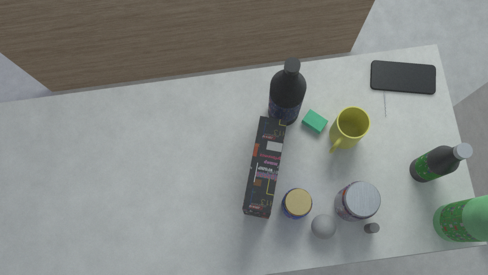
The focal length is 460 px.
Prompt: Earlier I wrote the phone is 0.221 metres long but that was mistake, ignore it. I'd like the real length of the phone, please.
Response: 0.16 metres, roughly.

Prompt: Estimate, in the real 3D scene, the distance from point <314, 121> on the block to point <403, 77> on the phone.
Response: Close to 0.254 metres.

